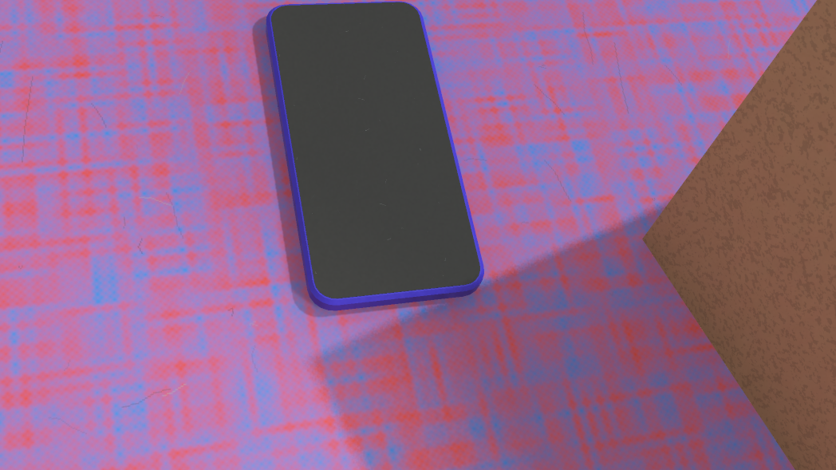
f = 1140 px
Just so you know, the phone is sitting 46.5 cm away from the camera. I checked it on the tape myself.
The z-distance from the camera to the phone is 46.5 cm.
